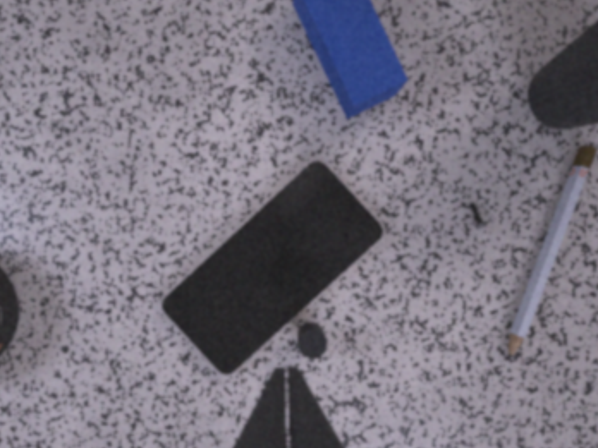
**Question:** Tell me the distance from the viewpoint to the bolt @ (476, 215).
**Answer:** 28.4cm.

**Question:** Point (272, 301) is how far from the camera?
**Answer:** 27.5cm.

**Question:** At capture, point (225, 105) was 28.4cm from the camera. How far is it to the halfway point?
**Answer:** 14.2cm.

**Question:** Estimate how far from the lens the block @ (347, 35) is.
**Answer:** 25.6cm.

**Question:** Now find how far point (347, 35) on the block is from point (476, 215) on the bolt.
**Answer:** 14.2cm.

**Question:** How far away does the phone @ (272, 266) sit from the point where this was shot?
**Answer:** 27.6cm.

